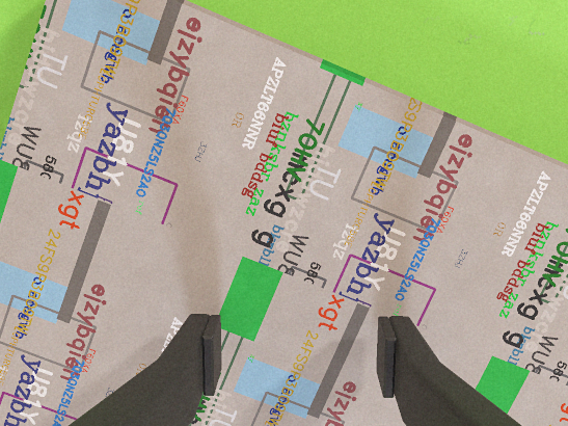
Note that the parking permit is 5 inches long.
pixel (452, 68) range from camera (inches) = 6
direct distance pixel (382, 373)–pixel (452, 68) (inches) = 3
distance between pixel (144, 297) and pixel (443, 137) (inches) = 3
